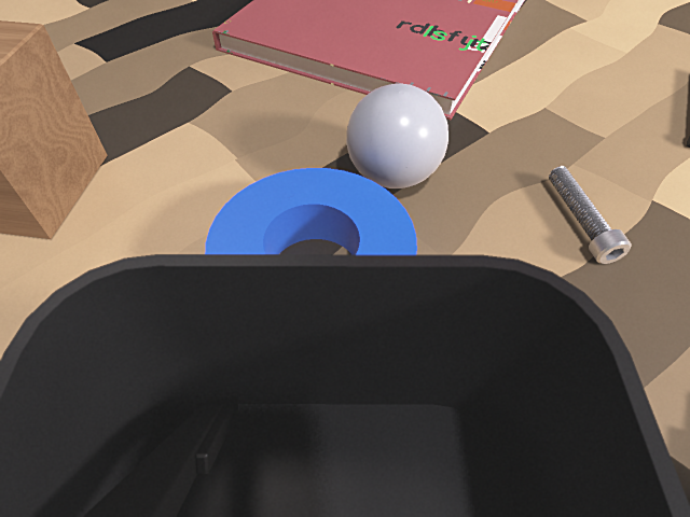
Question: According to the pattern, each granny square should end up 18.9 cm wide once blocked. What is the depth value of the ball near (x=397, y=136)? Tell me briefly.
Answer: I'd say 17.5 cm.

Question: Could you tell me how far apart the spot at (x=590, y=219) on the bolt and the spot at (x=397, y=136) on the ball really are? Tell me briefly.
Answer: 7.8 cm

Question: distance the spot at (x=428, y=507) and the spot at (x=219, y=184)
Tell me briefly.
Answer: approx 14.4 cm

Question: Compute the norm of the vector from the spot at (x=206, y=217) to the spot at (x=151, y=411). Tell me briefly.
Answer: My estimate is 8.8 cm.

